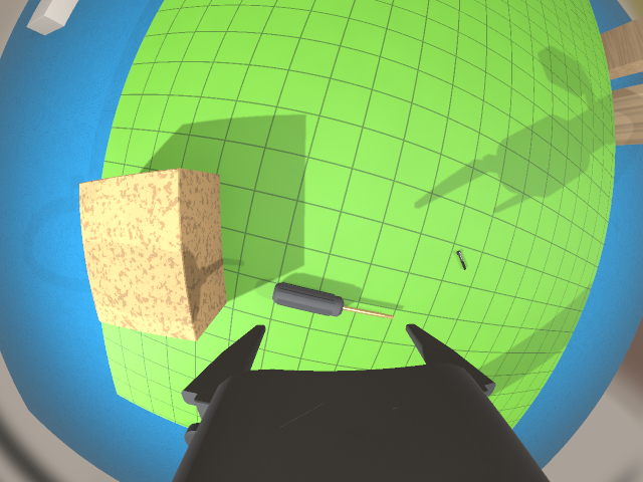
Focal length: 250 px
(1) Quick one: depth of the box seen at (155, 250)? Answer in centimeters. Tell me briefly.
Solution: Roughly 15.4 cm.
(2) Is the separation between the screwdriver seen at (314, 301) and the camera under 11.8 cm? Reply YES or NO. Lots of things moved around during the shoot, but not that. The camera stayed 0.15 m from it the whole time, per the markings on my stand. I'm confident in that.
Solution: NO
